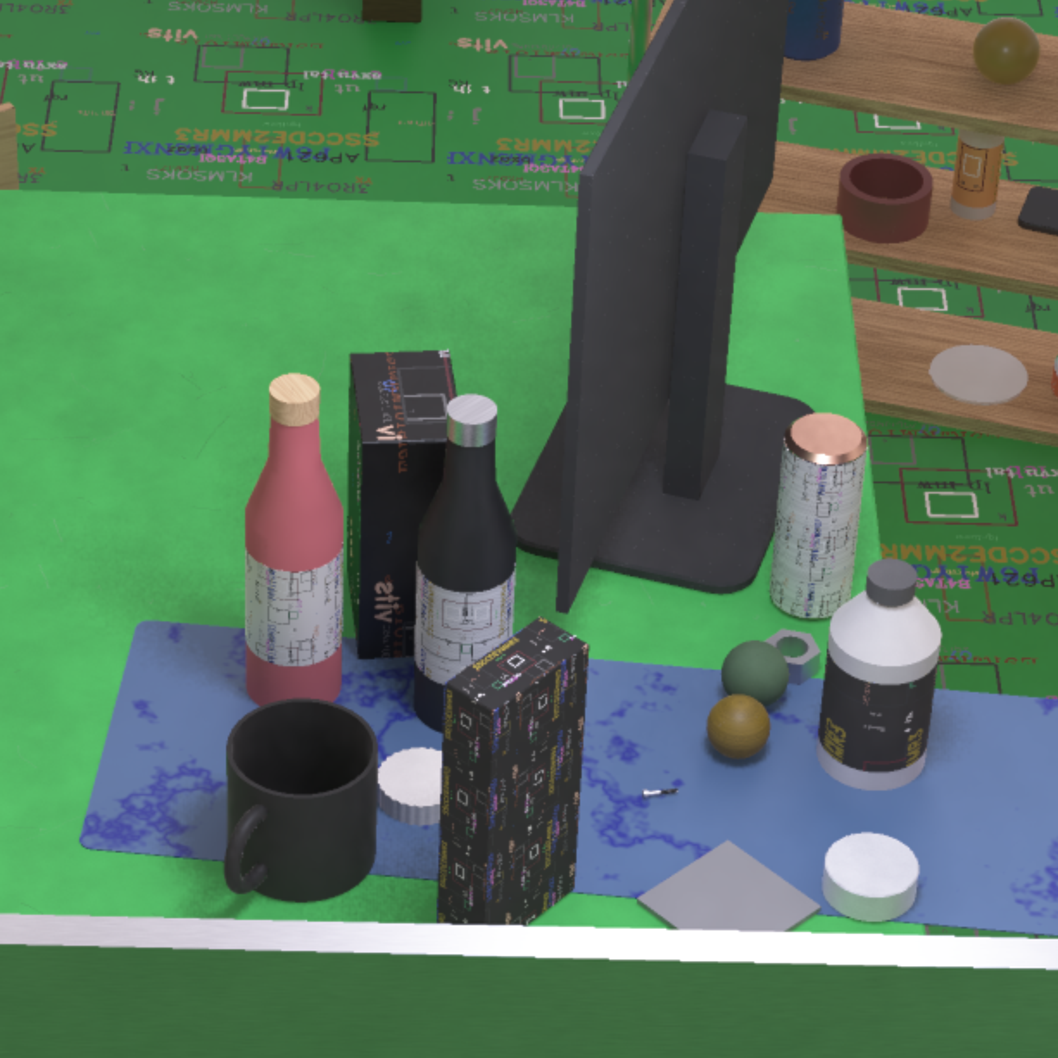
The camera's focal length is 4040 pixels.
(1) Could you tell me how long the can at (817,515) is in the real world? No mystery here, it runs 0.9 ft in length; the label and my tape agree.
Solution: 0.9 ft
